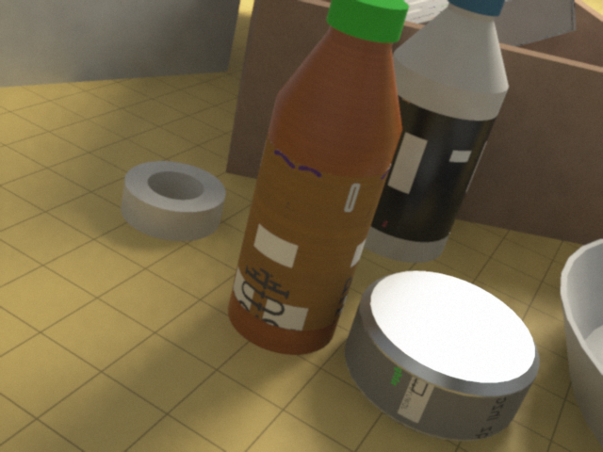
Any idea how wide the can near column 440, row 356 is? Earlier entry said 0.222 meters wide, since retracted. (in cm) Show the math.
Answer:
Depth ≈ 31.7 cm
Edge pixels: (356, 311), (522, 400)
Apparent size = √((522 − 356)² + (400 − 311)²) = 188 px
Focal length ≈ 720 px
Real size = depth × apparent size ÷ focal length = 31.7 × 188 ÷ 720 = 8.3 cm
